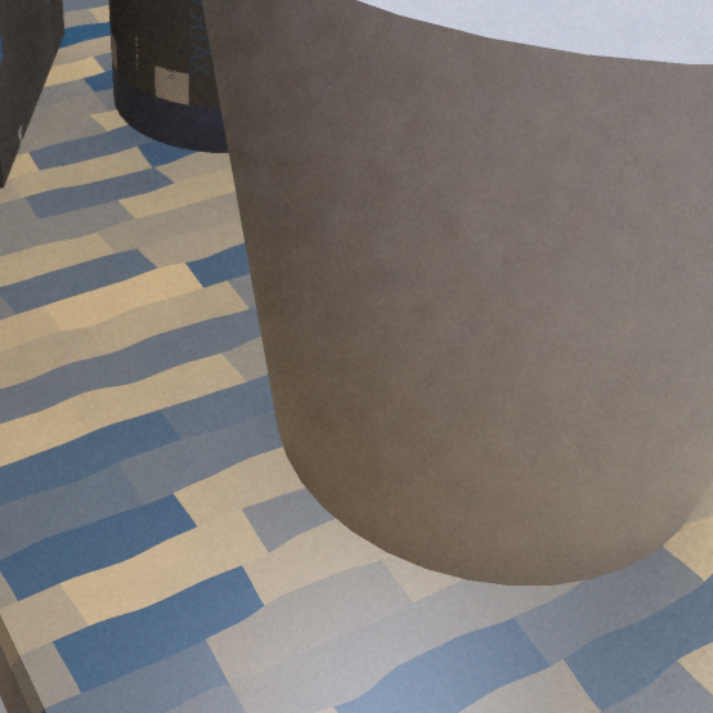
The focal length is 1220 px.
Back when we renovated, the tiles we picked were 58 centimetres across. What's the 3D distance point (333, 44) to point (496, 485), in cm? Around 8.8 centimetres.
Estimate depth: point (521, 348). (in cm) Around 18.7 centimetres.
